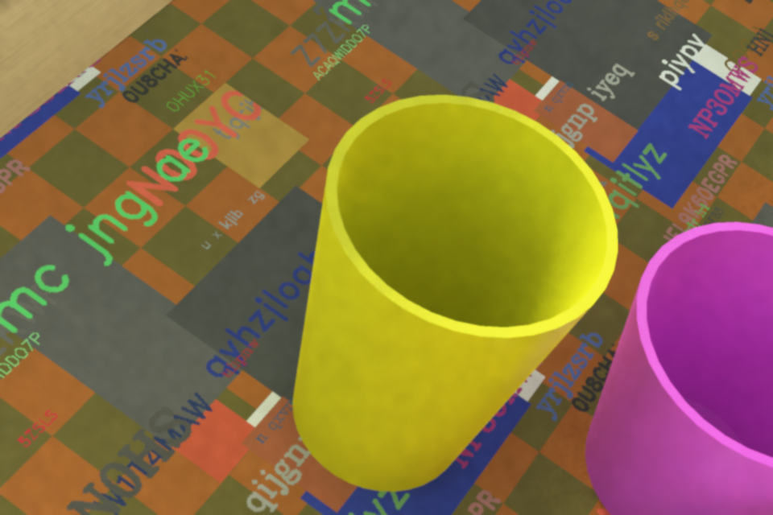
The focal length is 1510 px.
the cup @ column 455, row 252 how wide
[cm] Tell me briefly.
Roughly 7.6 cm.
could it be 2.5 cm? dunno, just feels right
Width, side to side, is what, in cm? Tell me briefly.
7.6 cm, roughly.
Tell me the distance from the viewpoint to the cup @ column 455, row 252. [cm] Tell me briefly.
Approximately 46.6 cm.
